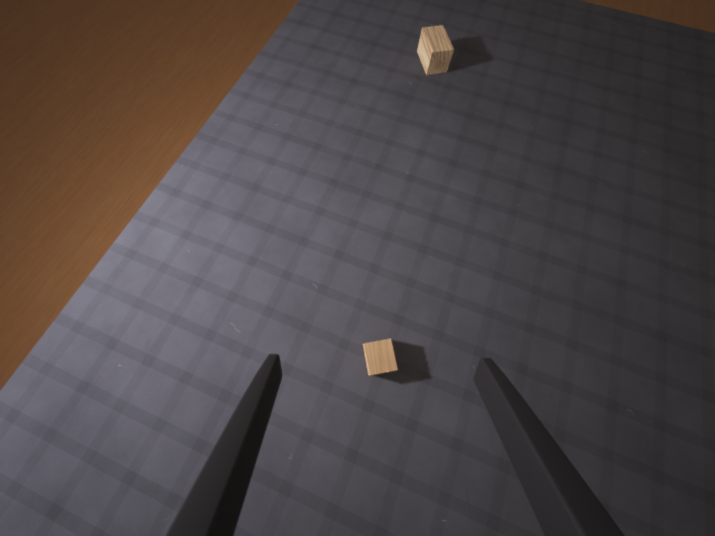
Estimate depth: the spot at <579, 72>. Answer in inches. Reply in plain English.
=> The spot at <579, 72> has a depth from the camera of 13.6 in.
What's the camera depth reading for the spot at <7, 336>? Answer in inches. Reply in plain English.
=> Measured from the camera, the spot at <7, 336> is 32.6 in away.
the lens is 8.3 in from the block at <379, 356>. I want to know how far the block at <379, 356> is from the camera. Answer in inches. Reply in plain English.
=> The block at <379, 356> sits 8.3 in from the camera.
